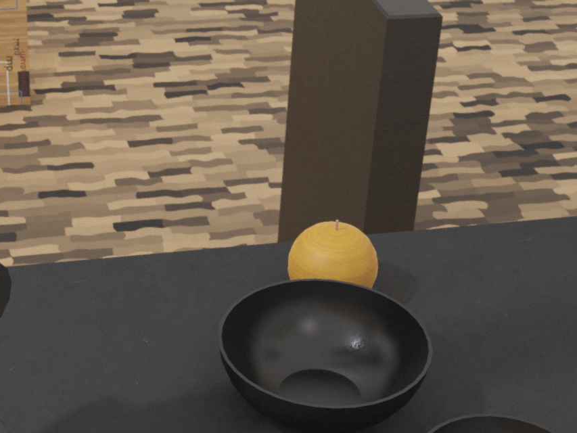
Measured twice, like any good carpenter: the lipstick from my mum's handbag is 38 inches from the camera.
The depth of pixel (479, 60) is 137.5 inches.
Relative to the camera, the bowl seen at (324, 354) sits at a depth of 43.6 inches.
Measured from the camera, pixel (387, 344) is 43 inches away.
